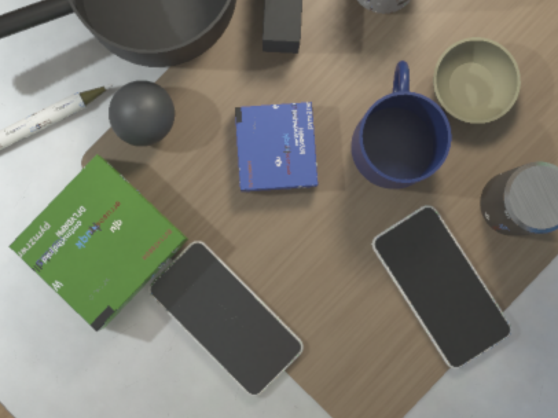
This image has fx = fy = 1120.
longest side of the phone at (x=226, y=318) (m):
0.156
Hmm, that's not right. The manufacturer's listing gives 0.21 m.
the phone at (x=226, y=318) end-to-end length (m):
0.21
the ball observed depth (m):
1.47
